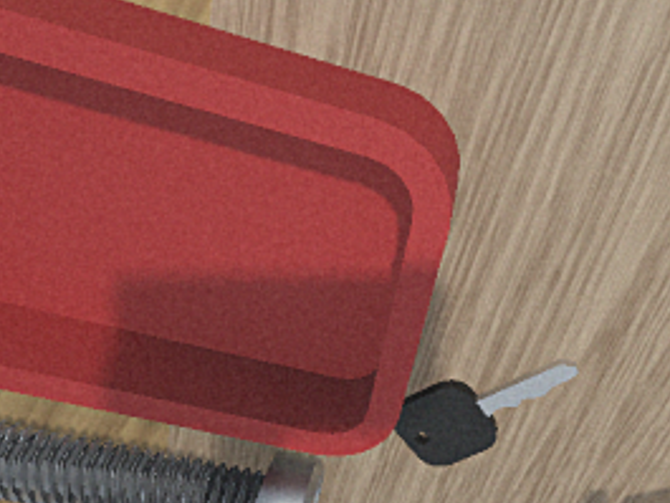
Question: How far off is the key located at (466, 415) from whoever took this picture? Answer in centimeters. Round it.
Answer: 18

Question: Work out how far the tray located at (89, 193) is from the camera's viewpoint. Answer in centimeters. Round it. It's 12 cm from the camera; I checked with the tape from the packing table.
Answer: 12

